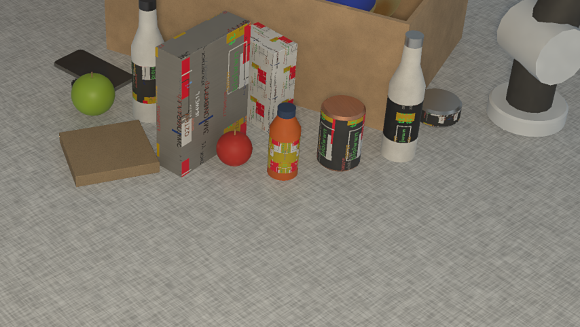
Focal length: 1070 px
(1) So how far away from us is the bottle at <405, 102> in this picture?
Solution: 1.77 meters
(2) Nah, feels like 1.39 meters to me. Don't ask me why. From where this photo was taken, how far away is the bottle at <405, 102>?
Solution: 1.77 meters
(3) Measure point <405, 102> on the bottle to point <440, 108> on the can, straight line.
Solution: 0.17 meters
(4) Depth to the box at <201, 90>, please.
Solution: 1.71 meters
